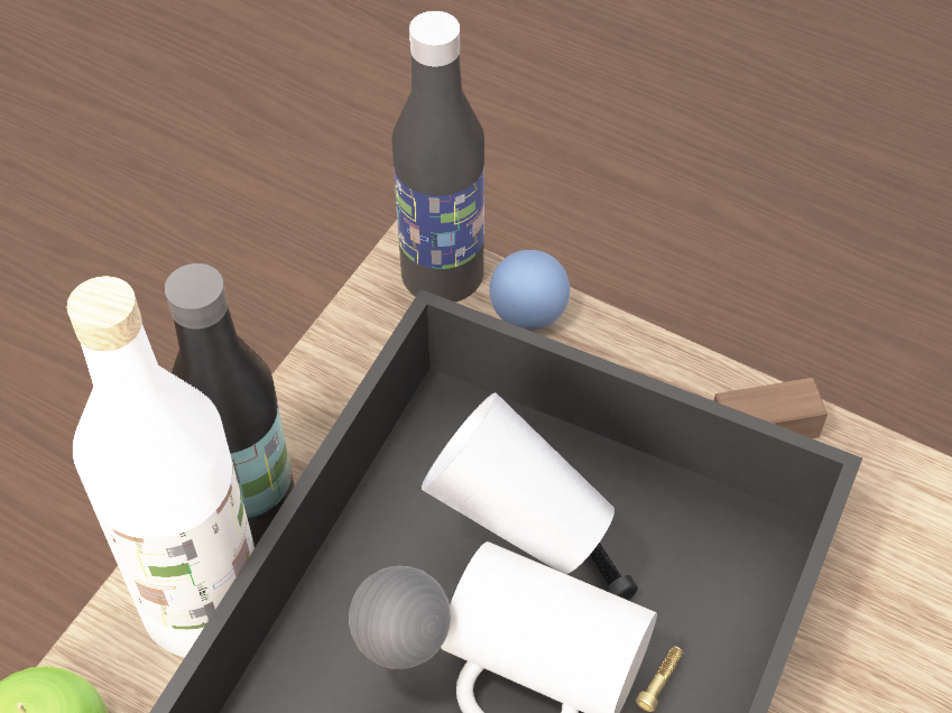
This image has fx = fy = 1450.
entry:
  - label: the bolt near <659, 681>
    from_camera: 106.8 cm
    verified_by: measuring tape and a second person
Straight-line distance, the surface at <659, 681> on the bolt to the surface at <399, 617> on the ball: 21.6 cm.
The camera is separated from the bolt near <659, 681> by 106.8 cm.
